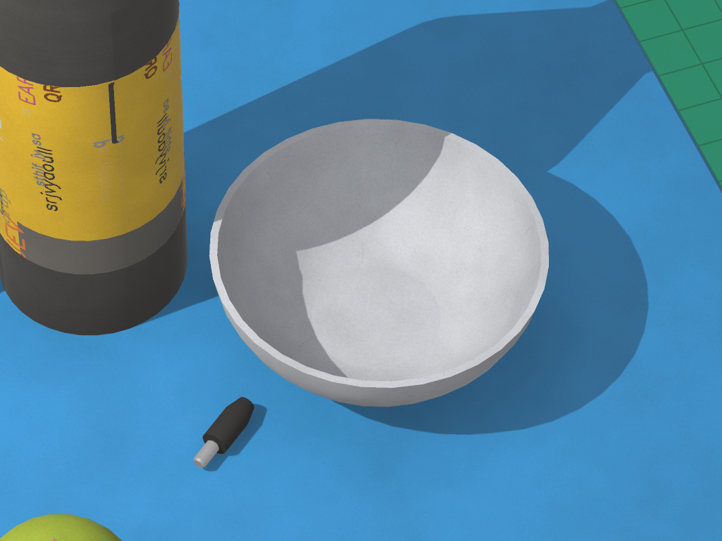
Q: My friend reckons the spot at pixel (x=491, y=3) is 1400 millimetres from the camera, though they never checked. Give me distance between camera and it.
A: 1321 millimetres
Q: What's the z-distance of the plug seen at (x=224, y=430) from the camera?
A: 1170 millimetres
